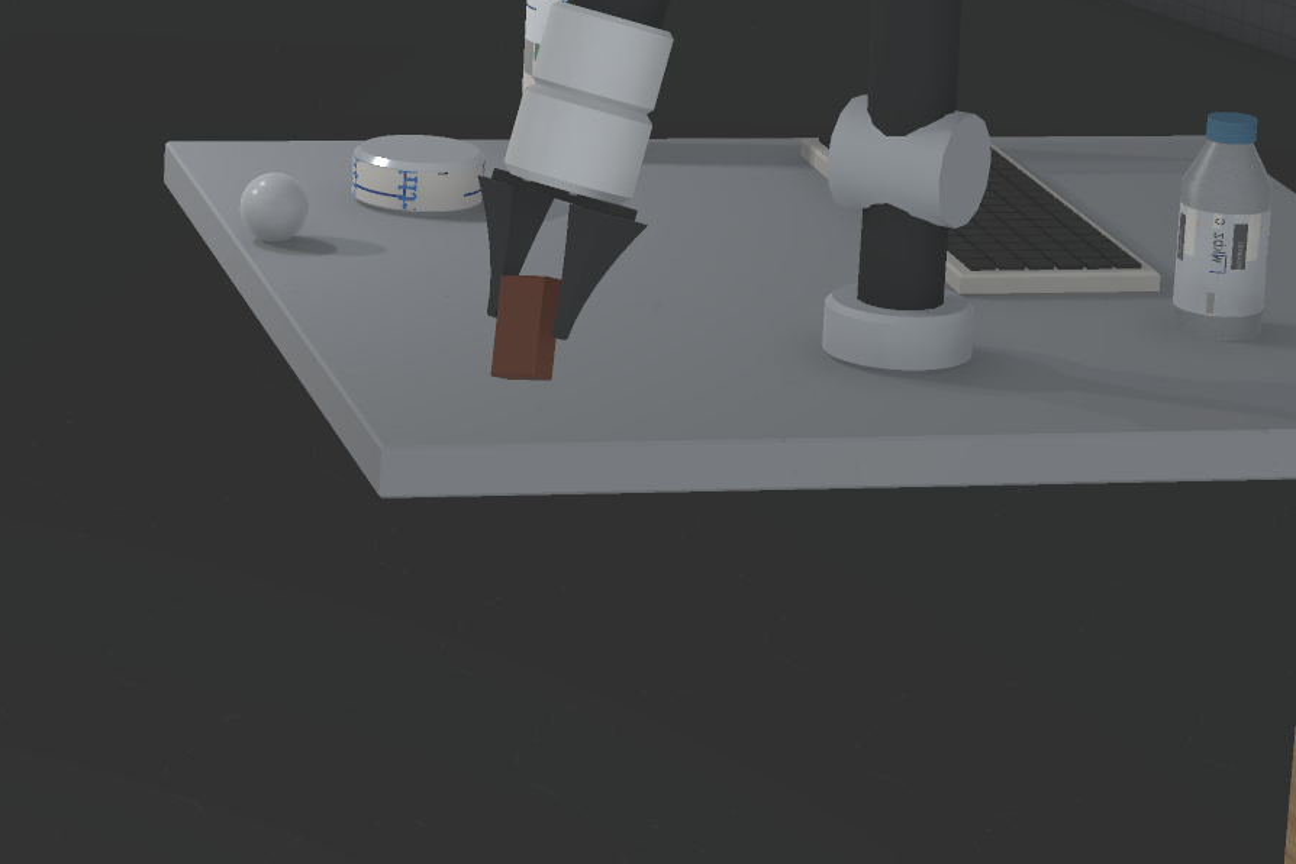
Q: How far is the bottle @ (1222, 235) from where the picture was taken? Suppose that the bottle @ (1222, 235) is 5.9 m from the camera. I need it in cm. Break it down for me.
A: Distance from the camera = 590.0 cm, as given
There's nothing to calculate: the depth is 590.0 cm.
